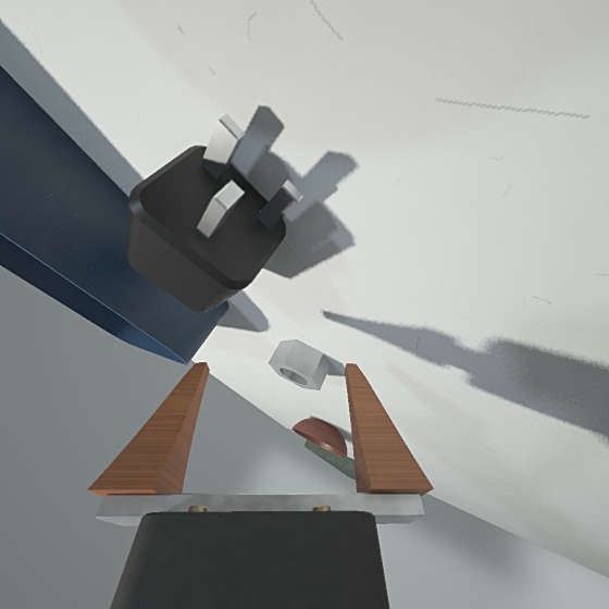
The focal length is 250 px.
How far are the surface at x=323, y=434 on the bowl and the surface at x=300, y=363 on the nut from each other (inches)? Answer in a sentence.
That's roughly 9.6 inches.
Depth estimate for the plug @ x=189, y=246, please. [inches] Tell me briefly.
Roughly 2.9 inches.
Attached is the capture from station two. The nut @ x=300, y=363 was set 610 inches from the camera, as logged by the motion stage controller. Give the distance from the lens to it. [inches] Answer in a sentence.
About 7 inches, going by the photo. Is 610 inches a typo?
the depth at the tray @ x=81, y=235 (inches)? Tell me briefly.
Roughly 4.7 inches.
